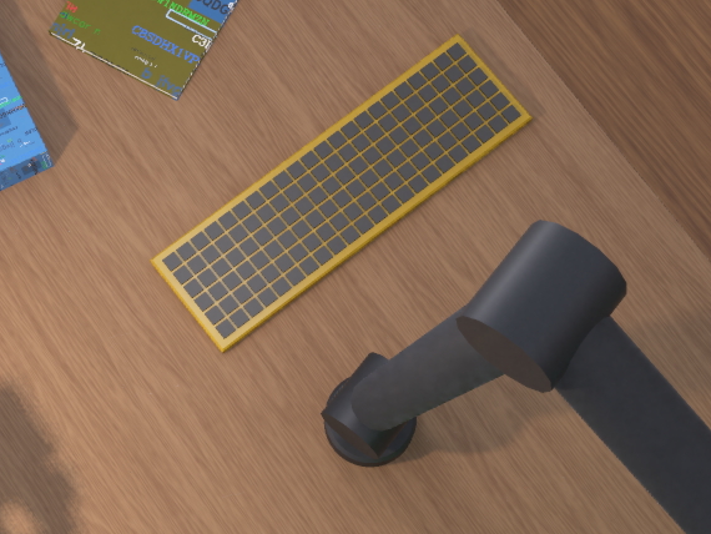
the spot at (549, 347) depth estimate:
0.96 metres
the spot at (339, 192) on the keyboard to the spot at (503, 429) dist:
0.31 metres
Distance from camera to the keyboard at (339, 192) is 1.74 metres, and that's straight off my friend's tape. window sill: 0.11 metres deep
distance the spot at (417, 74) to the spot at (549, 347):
0.87 metres
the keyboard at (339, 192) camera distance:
1.74 metres
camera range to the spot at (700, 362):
1.72 metres
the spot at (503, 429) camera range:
1.69 metres
